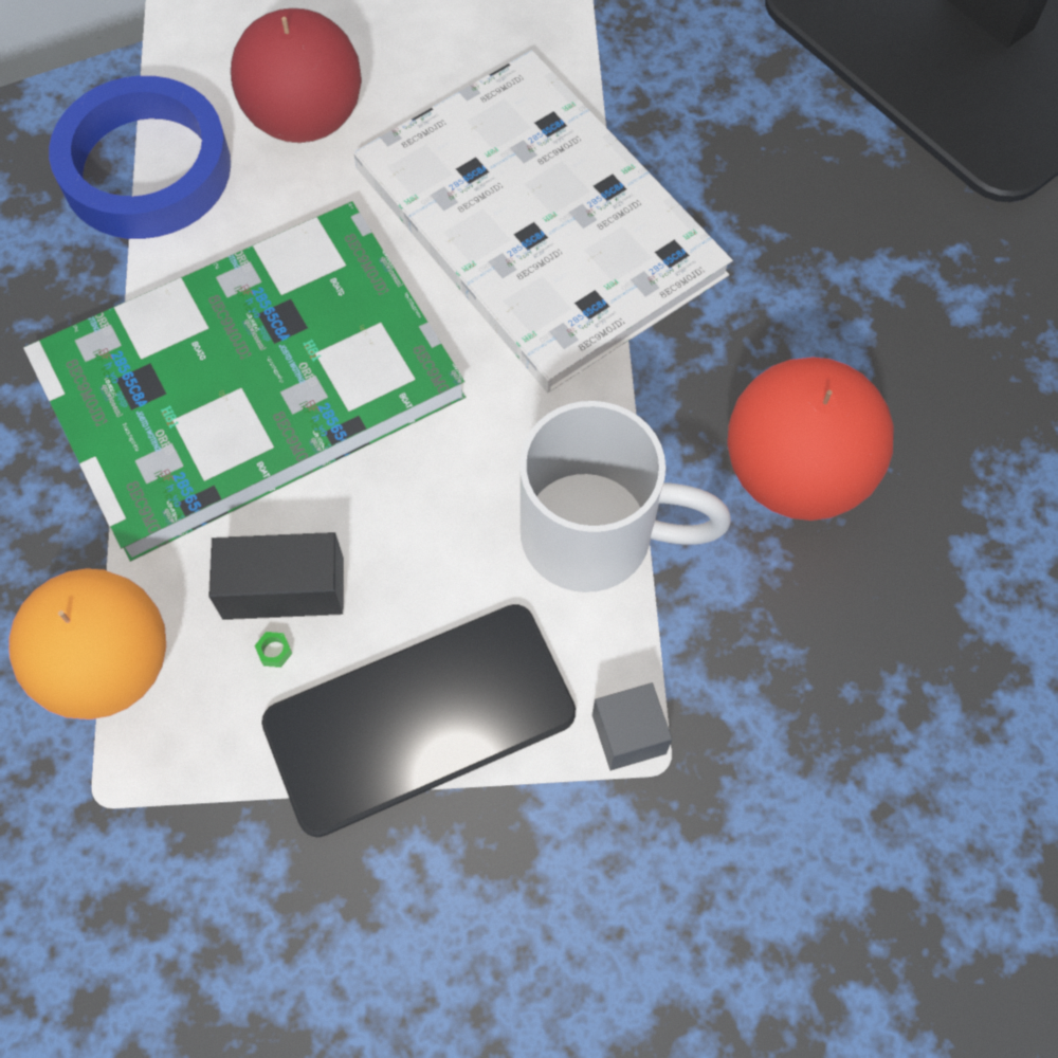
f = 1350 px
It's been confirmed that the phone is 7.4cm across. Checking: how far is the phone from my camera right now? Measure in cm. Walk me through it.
Real size = 7.4 cm (as stated)
Opposite edges: (389, 655), (445, 783)
Size in pixels = √((445 - 389)² + (783 - 655)²) = 140 px
Depth = focal length · real size / size in pixels = 1350 · 7.4 / 140 = 71.4 cm
